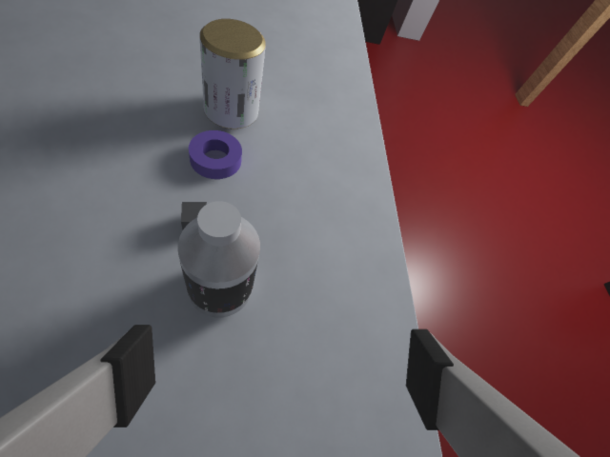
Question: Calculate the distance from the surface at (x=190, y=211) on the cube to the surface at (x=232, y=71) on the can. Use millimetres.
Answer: Somewhere around 167 millimeters.

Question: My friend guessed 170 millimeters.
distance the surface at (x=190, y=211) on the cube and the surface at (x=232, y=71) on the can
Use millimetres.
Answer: My estimate is 167 millimeters.

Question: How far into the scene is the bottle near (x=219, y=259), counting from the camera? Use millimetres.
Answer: Estimated at 251 millimeters.

